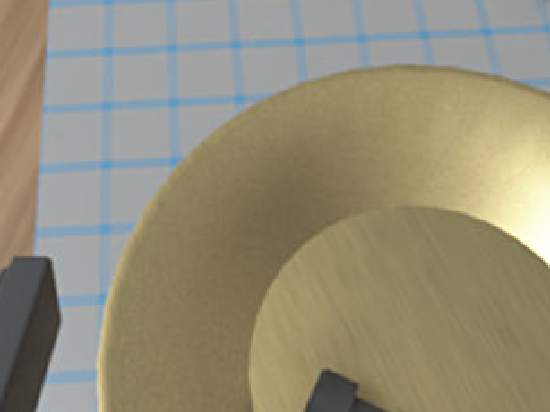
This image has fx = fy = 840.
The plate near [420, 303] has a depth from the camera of 8.9 inches.
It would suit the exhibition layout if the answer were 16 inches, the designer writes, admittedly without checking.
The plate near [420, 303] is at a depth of 8.9 inches.
